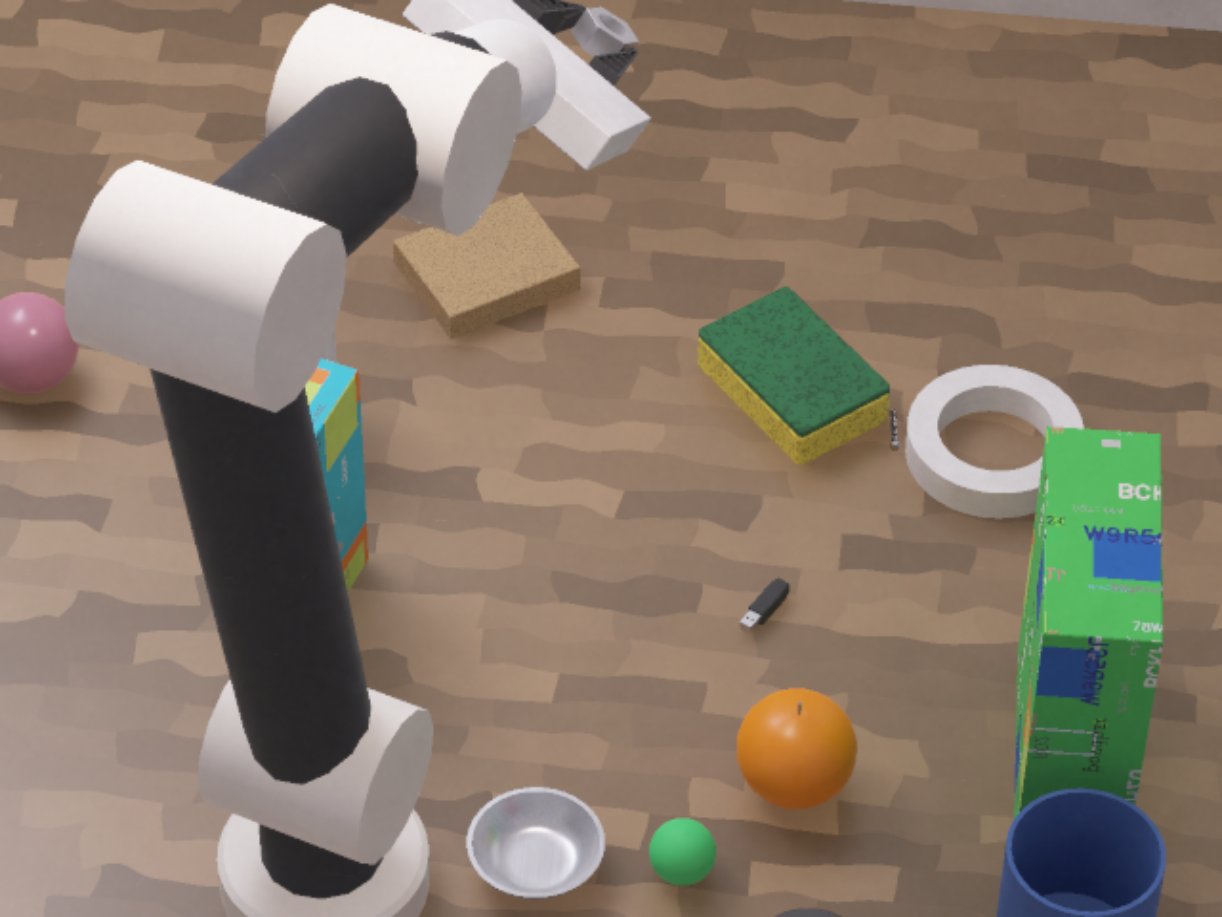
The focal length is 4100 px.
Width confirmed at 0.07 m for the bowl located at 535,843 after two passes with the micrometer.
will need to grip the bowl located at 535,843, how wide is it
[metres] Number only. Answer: 0.07
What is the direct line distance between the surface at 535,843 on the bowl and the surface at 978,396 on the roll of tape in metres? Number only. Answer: 0.4
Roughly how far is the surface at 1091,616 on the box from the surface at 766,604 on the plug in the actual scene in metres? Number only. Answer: 0.27
